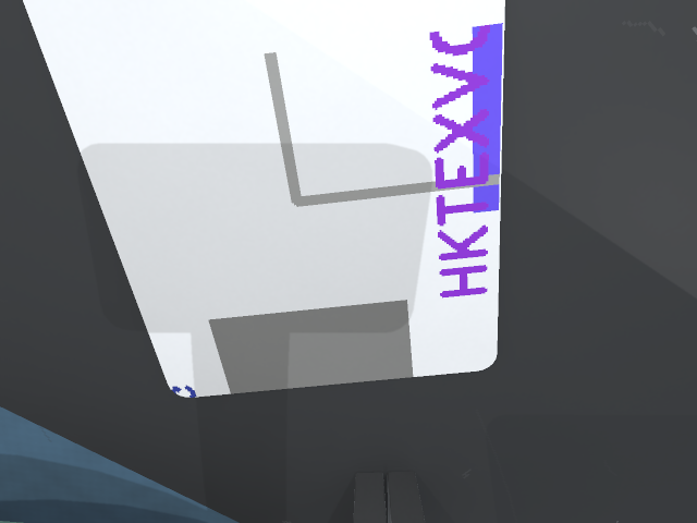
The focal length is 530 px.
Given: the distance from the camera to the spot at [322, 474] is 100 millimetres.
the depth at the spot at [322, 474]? 100 millimetres
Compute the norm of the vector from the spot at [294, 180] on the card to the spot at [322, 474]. Approx. 59 millimetres
